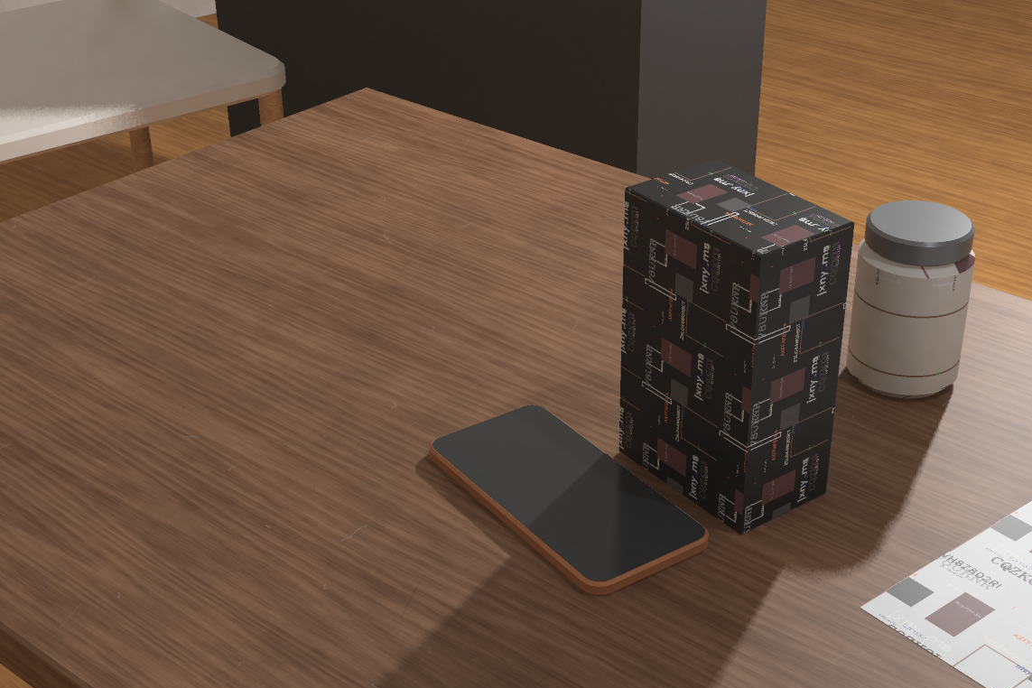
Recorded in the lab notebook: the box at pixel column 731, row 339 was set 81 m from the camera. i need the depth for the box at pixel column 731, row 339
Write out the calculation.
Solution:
81 m can't be right, so I'll go by the picture.
True size ≈ 11.6 cm
Edges: (621, 335), (839, 358)
Size in the image = √((839 - 621)² + (358 - 335)²) = 219 px
Focal length ≈ 1560 px
Depth = focal length × true size / size in the image = 1560 × 11.6 / 219 = 82.6 cm
